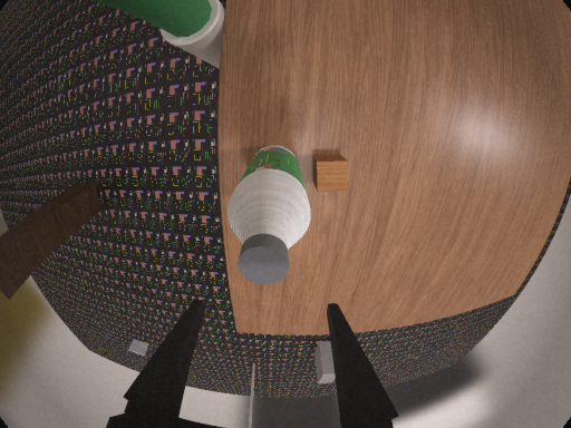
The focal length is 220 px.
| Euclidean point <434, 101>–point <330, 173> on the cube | 21.4 cm. |
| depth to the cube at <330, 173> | 26.8 cm. |
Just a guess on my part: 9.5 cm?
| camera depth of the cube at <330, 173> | 26.8 cm. |
